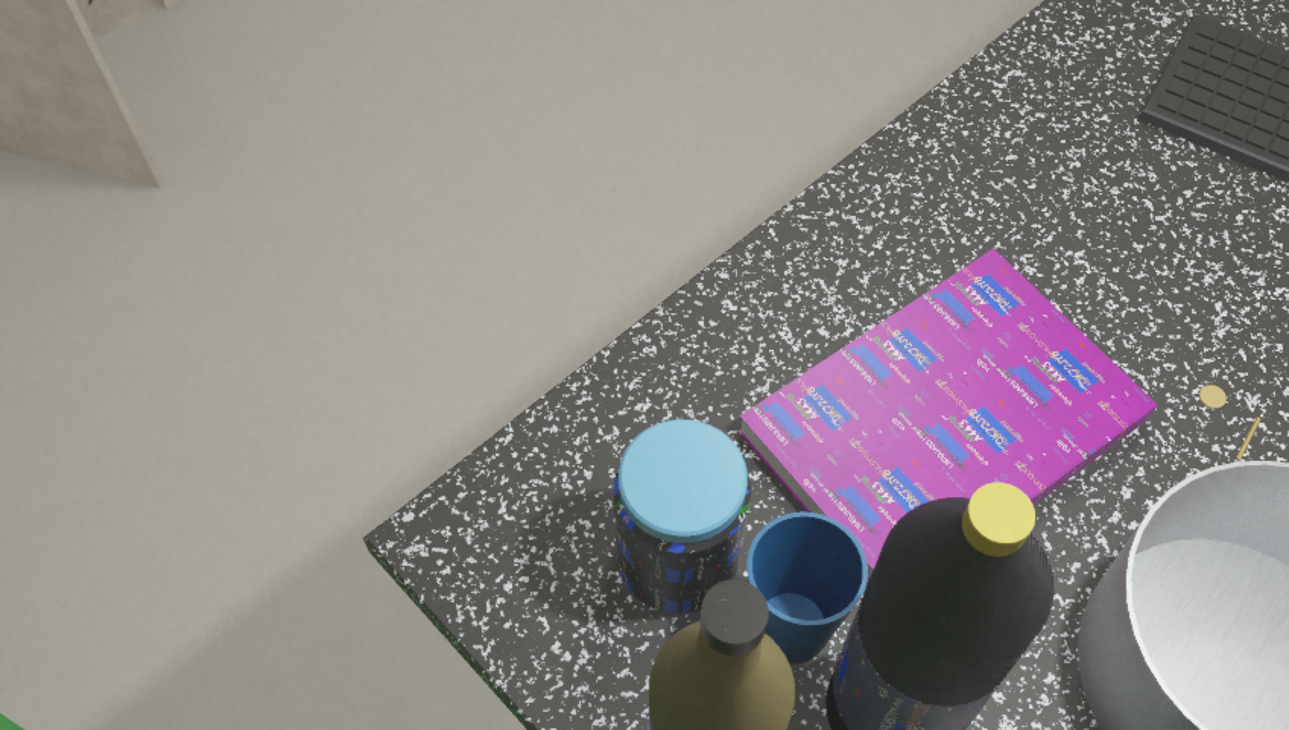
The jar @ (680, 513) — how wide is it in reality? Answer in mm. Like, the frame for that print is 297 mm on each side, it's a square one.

81 mm

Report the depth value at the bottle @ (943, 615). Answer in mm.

646 mm

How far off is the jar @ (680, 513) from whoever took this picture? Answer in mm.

804 mm

